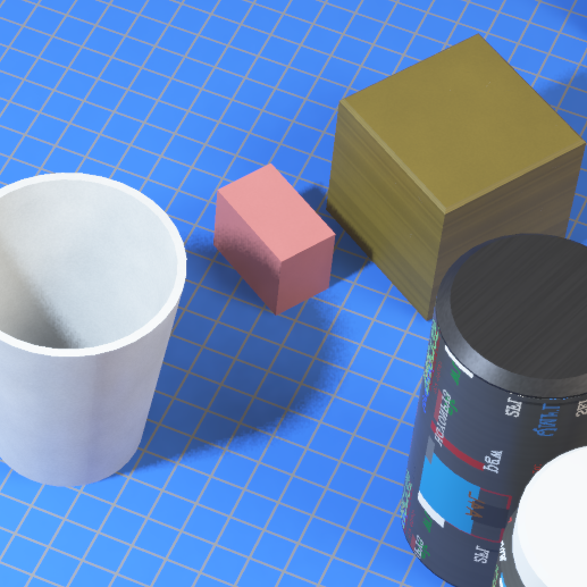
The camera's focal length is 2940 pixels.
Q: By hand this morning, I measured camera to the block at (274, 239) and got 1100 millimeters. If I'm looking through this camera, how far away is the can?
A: 946 millimeters
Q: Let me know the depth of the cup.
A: 1074 millimeters
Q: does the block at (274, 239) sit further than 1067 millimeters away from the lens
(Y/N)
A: Y
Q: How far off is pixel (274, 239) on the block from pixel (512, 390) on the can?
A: 178 millimeters
